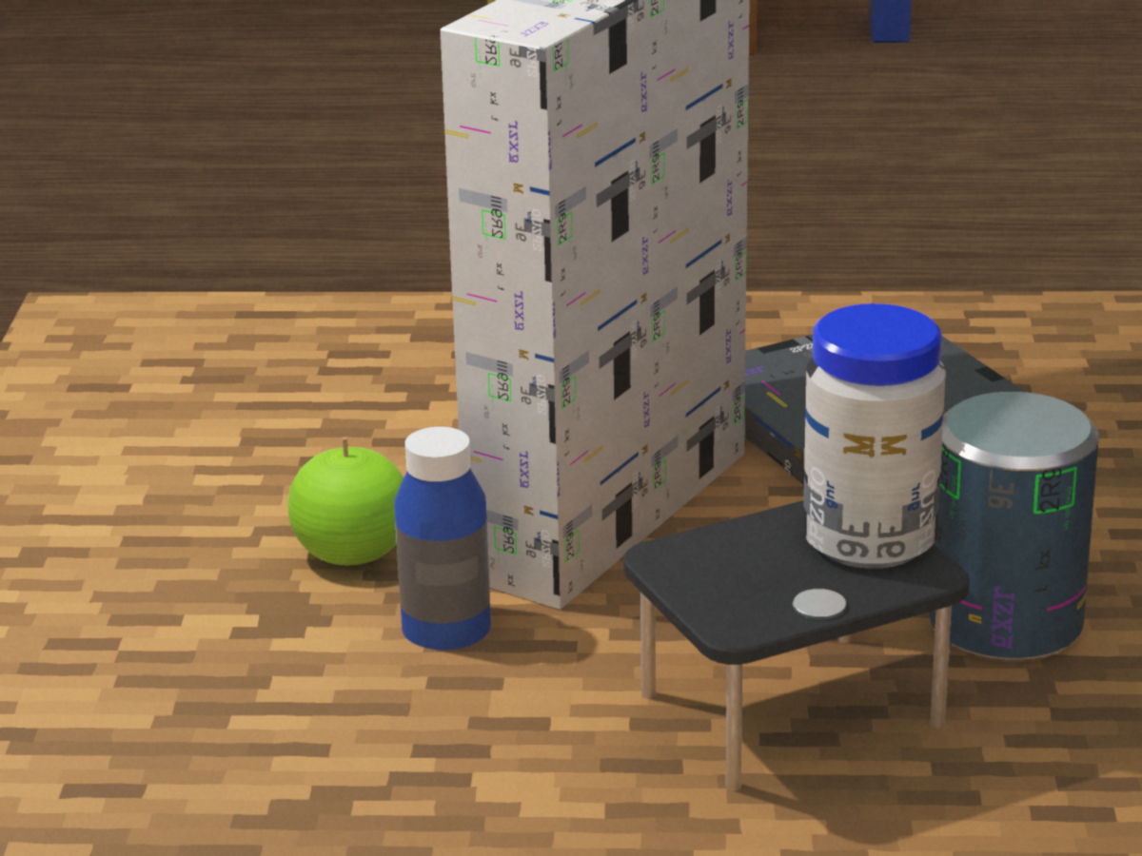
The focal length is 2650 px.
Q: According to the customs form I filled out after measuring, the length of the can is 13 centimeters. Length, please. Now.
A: 13 centimeters end to end.
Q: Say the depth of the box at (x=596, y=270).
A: 128 centimeters from the camera.
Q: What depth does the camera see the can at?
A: 123.9 centimeters.
